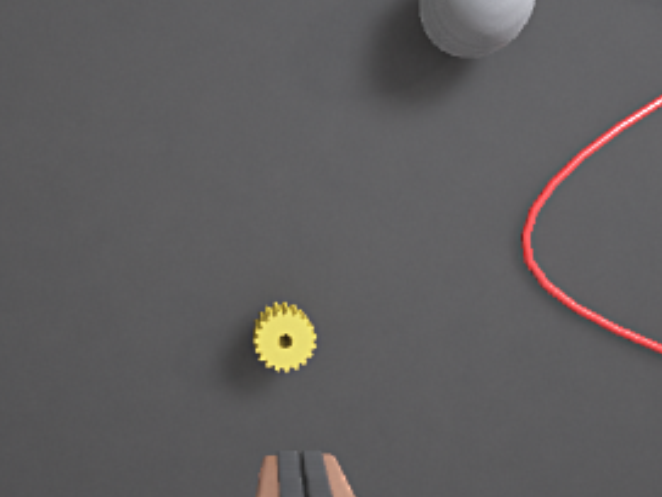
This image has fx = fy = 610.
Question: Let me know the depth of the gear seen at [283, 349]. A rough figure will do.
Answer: 25 cm

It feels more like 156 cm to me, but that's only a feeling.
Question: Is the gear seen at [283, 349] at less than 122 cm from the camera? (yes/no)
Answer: yes

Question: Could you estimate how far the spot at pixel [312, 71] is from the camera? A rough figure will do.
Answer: 27 cm

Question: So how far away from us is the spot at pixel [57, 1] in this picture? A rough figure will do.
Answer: 25 cm

